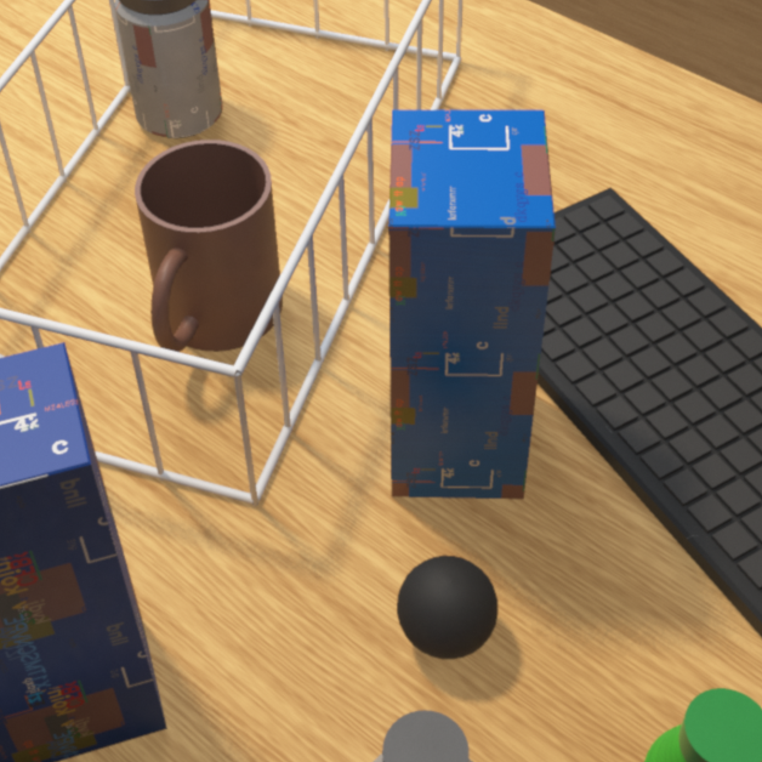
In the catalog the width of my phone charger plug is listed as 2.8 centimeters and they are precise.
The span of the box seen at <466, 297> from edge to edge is 7 centimeters.
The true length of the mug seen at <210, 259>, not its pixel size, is 12.3 centimeters.
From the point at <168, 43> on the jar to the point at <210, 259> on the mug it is 19.4 centimeters.
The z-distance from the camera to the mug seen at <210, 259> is 72.9 centimeters.
